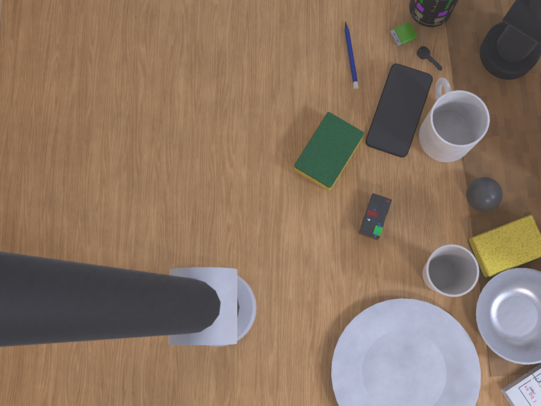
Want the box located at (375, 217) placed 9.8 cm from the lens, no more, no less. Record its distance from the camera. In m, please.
1.119 m.
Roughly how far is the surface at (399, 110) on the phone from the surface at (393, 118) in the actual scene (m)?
0.016 m.
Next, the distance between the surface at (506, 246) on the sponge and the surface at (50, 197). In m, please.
0.75 m.
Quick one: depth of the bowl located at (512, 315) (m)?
1.105 m.
